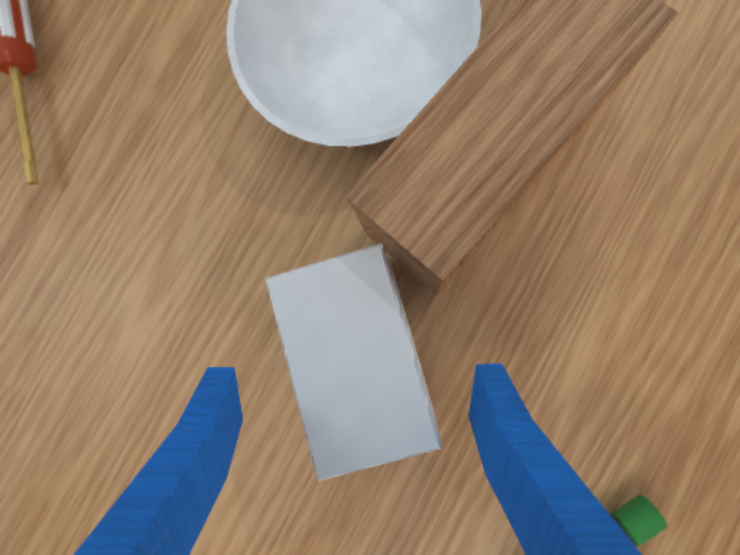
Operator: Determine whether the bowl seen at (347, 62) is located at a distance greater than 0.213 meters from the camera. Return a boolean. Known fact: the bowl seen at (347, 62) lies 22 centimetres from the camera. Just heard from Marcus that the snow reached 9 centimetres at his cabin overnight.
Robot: True.
